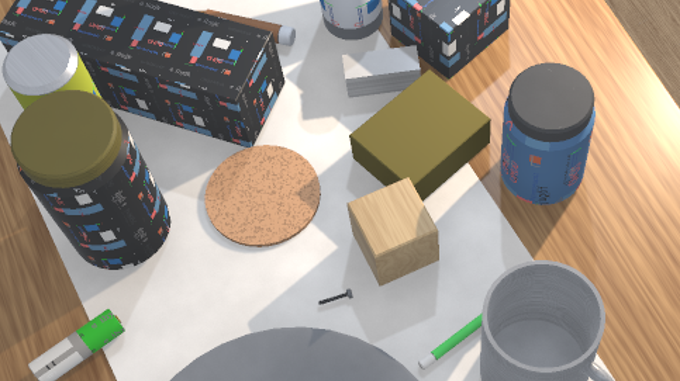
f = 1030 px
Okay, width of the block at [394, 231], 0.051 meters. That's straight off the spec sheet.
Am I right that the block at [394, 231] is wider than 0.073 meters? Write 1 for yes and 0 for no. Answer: 0
